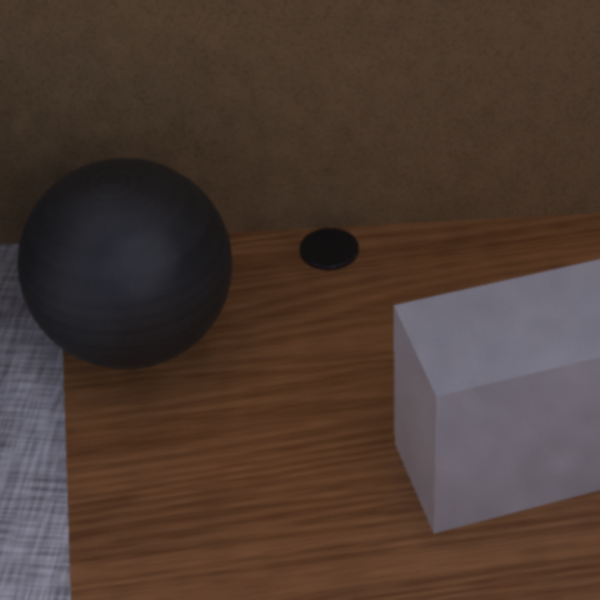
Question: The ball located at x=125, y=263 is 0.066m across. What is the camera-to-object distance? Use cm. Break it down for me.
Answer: Physical span ~ 6.6 cm (given)
Opposite edges: (18, 263), (231, 263)
Span in pixels = 231 - 18 = 213 px
Focal length ~ 1550 px
Distance from the camera = focal length * physical span / span in pixels = 1550 * 6.6 / 213 = 48.0 cm
